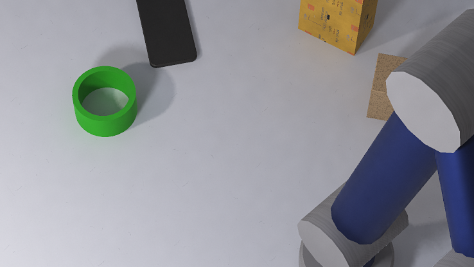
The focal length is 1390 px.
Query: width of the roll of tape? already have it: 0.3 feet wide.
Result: 0.3 feet
